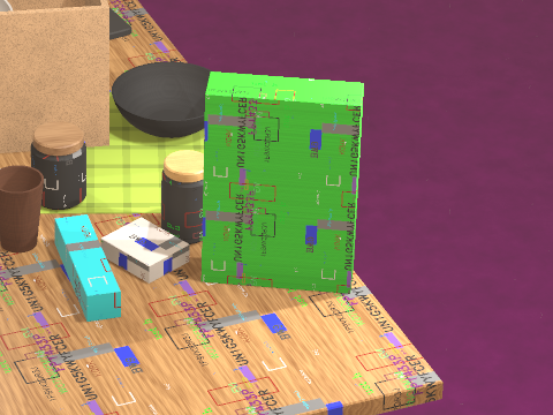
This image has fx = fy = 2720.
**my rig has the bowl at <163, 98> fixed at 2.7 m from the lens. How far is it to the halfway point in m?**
1.35 m

